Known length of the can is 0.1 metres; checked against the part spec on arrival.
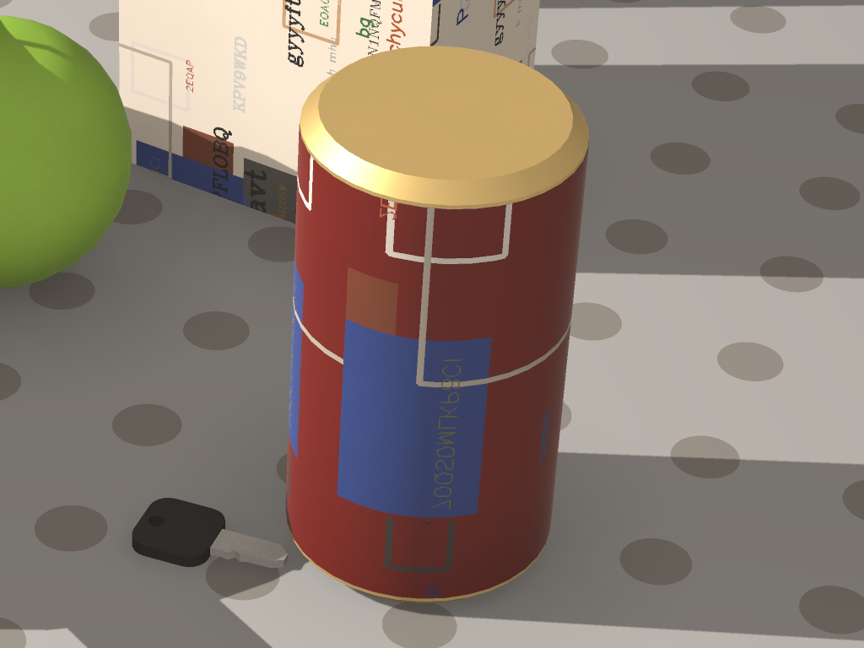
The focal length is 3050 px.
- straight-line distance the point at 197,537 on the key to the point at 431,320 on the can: 0.076 metres
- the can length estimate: 0.1 metres
